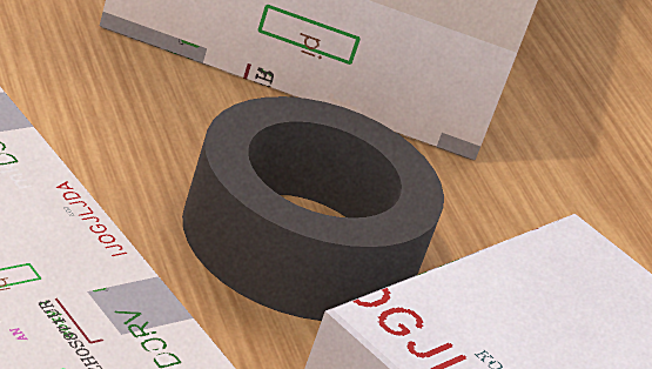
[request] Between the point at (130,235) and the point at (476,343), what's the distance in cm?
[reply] A straight line from the point at (130,235) to the point at (476,343) would be 7.6 cm long.
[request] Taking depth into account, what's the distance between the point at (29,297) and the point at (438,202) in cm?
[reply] The Euclidean distance from the point at (29,297) to the point at (438,202) measures 10.4 cm.
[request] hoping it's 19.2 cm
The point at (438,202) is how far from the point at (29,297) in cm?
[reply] Taking depth into account, the point at (29,297) and the point at (438,202) are 10.4 cm apart.
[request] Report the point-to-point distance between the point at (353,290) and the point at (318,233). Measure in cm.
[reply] As the crow flies, the point at (353,290) to the point at (318,233) is 1.5 cm.
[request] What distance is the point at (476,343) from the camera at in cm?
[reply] The point at (476,343) sits 37.6 cm from the camera.
